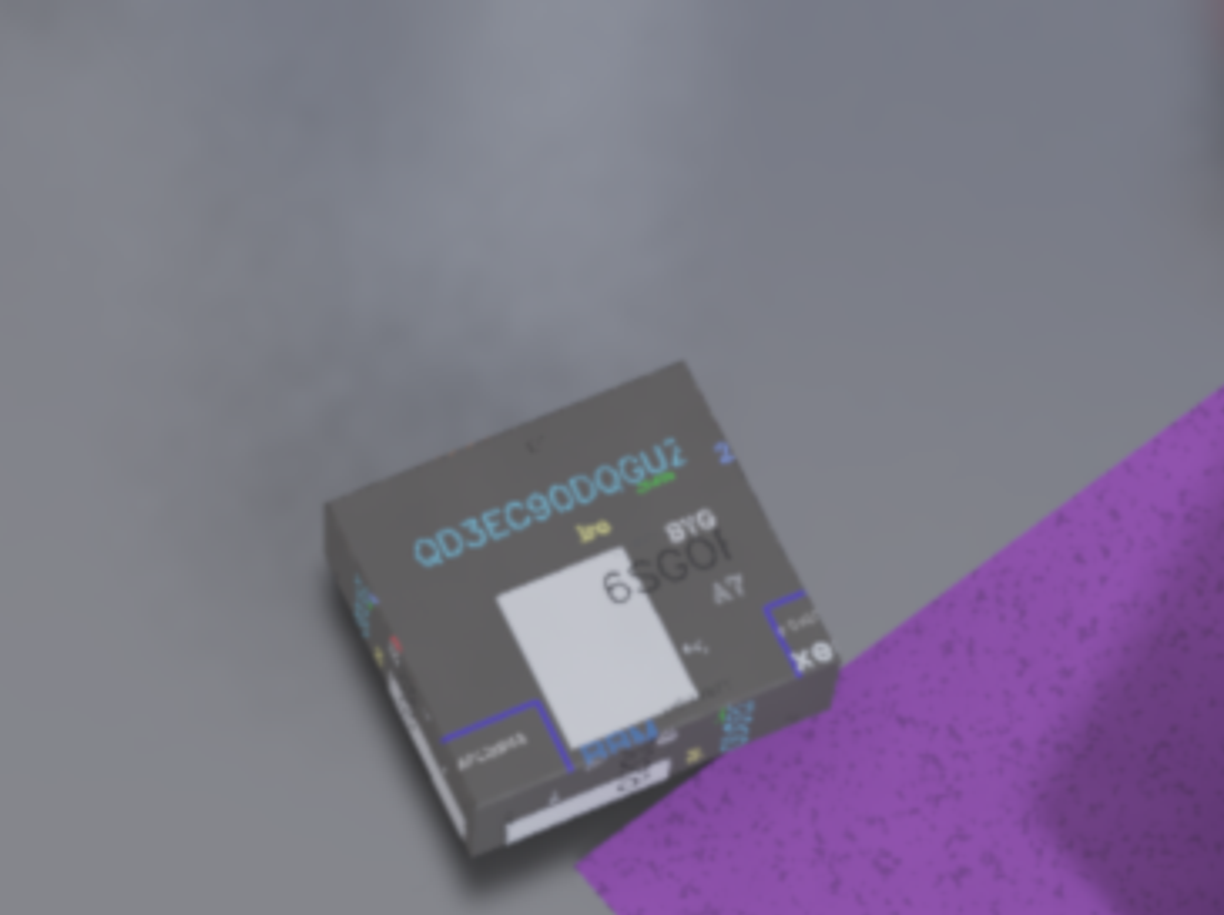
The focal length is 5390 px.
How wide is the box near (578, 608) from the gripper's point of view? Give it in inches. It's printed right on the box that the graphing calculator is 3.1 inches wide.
3.4 inches
